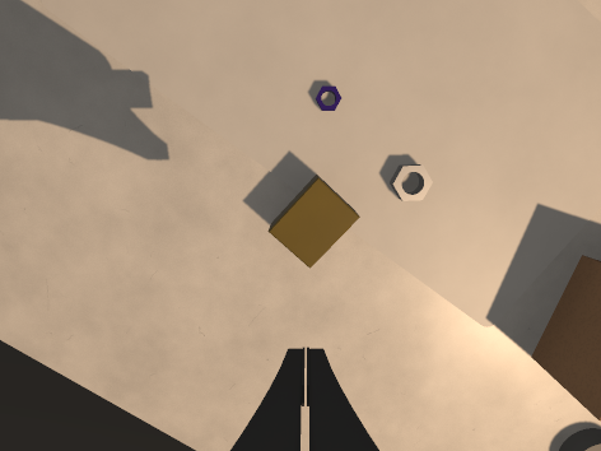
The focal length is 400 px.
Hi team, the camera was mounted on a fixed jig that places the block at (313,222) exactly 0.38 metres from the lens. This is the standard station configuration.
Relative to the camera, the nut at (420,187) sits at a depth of 0.405 metres.
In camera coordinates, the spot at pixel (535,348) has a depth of 0.455 metres.
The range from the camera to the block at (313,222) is 0.38 metres.
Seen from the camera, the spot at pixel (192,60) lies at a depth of 0.394 metres.
